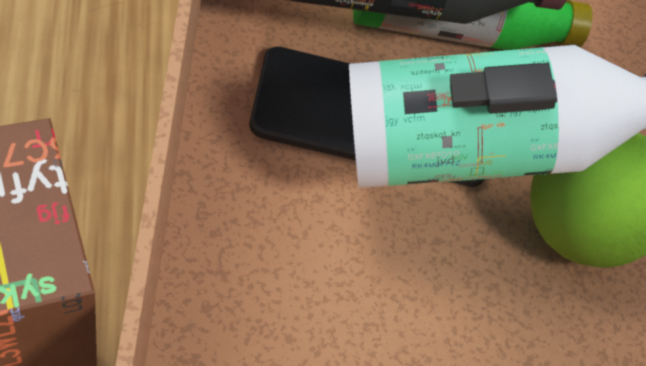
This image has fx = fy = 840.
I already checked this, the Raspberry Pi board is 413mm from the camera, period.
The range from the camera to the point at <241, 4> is 548mm.
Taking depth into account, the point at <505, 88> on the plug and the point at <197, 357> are 194mm apart.
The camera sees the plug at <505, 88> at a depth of 384mm.
